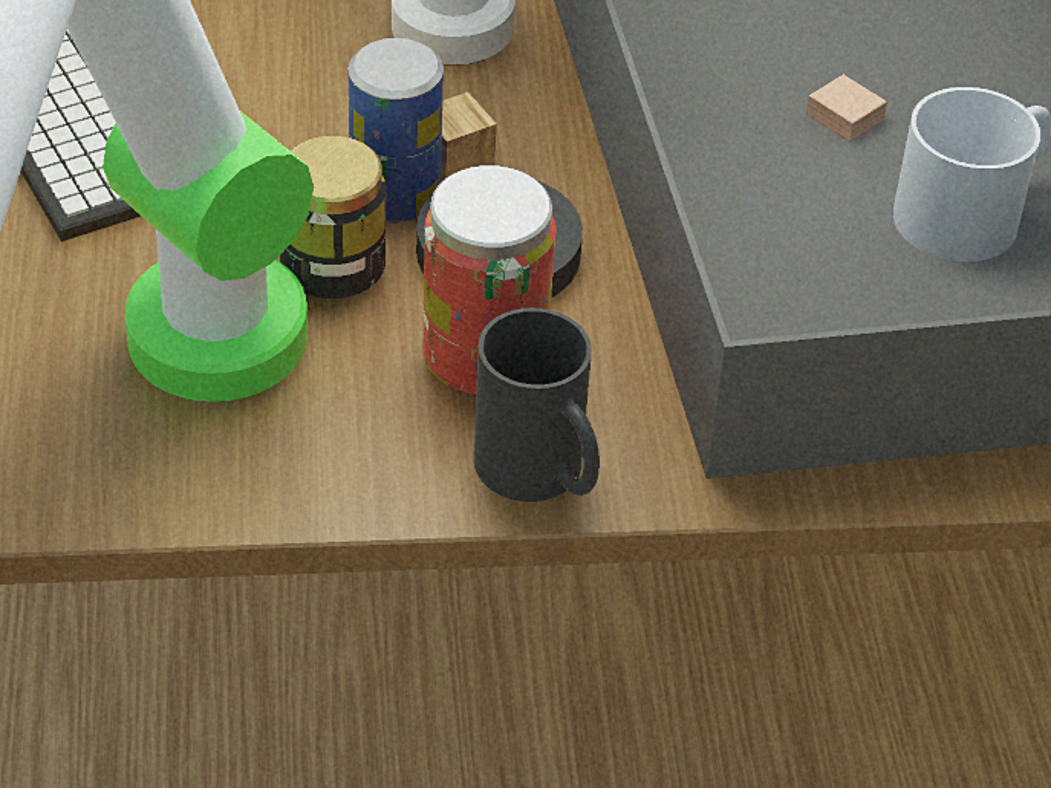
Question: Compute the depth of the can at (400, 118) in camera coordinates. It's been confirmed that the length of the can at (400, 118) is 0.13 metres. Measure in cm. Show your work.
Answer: Physical size: about 13.0 cm (given)
Edges: (396, 39), (396, 221)
Size in the image = 221 - 39 = 182 px
Focal length: about 2400 px
Distance = focal length * physical size / size in the image = 2400 * 13.0 / 182 = 171.4 cm
